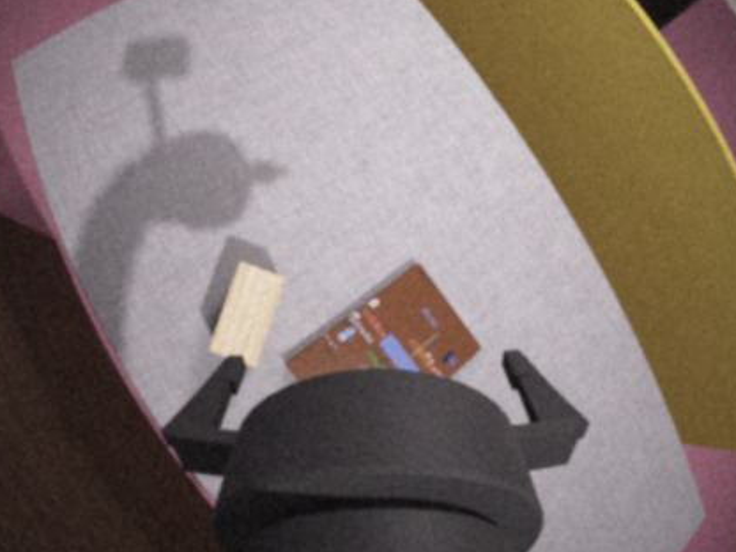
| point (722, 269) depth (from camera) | 51.9 centimeters |
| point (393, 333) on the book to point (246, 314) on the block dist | 16.1 centimeters |
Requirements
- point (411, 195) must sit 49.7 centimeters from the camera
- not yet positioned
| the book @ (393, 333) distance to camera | 44.7 centimeters |
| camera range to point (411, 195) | 48.6 centimeters |
